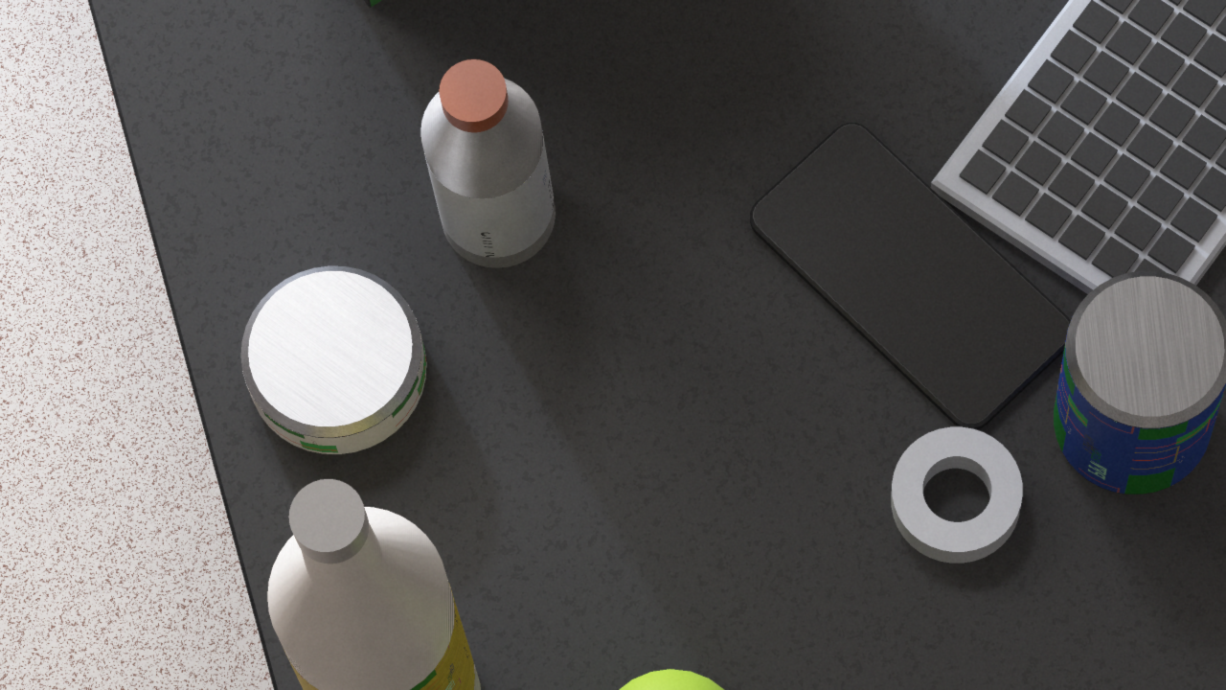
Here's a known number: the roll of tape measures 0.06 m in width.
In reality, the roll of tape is 0.06 m wide.
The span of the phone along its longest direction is 0.15 m.
